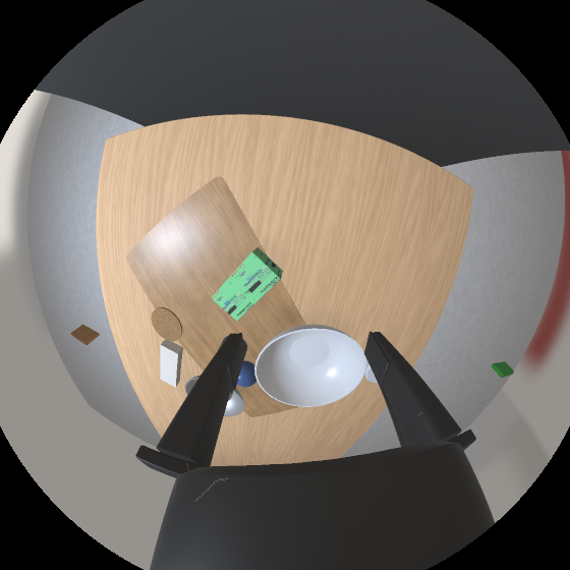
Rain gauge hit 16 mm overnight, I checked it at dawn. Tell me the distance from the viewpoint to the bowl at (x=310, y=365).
390 mm.

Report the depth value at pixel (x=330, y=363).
382 mm.

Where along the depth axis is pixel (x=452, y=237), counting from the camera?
286 mm.

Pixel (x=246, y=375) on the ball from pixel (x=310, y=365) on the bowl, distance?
134 mm.

